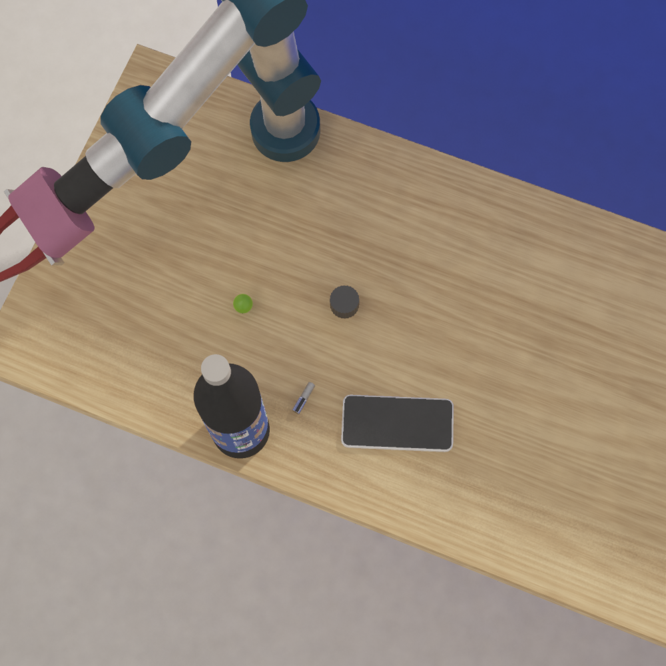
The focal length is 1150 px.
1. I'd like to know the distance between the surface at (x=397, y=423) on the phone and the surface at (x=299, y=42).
About 0.82m.
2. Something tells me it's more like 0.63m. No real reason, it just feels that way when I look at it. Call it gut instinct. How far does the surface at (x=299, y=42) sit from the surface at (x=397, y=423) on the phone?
About 0.82m.
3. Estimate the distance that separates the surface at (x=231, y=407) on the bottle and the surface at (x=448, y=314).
About 0.39m.
